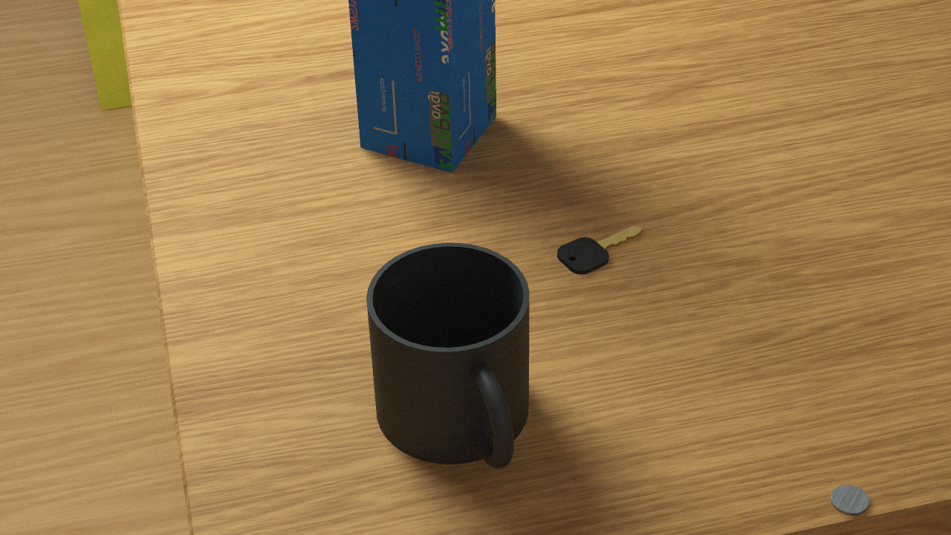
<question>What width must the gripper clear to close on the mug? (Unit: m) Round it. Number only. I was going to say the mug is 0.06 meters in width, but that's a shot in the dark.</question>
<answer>0.08</answer>
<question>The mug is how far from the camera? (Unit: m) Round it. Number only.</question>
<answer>0.76</answer>
